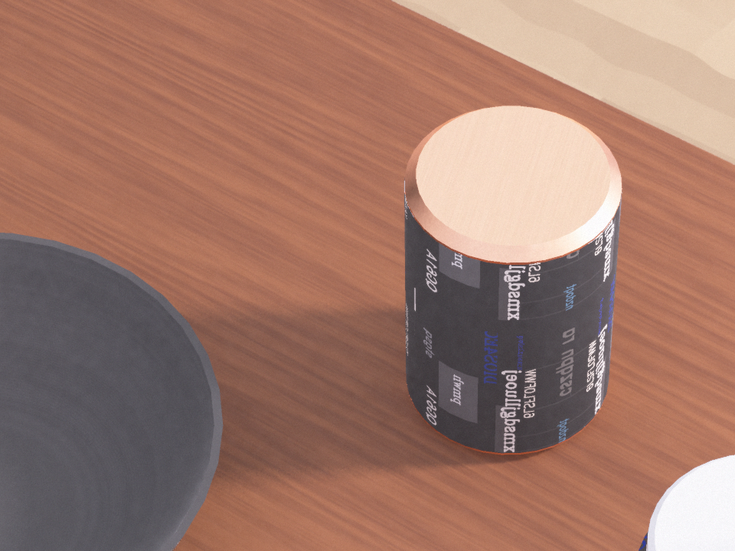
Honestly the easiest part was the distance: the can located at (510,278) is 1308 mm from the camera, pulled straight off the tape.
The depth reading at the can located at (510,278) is 1308 mm.
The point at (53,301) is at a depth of 1422 mm.
